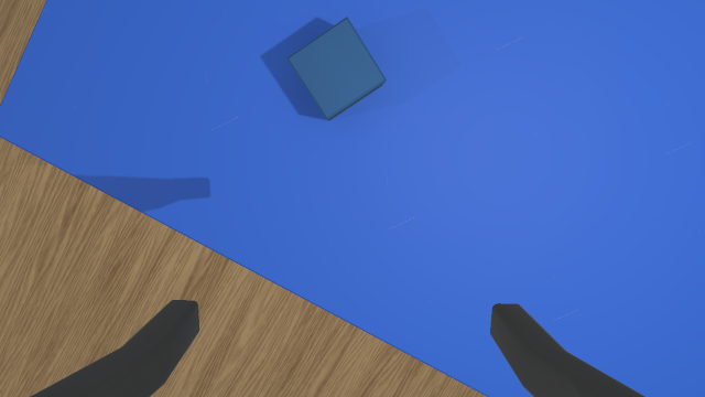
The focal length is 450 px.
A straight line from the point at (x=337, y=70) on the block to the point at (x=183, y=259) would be 41.6 inches long.
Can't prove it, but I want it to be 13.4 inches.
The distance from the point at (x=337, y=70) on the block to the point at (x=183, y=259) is 41.6 inches.
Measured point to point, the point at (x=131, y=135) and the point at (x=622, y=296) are 18 inches apart.
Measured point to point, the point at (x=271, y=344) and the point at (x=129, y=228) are 19.9 inches apart.
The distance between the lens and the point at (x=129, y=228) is 48.2 inches.
